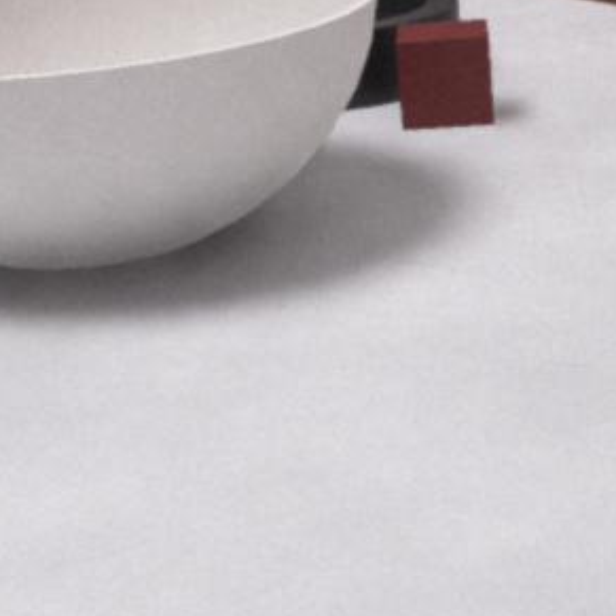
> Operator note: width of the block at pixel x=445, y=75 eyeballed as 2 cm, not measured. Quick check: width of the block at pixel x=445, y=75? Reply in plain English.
That'd be about 2.5 cm.
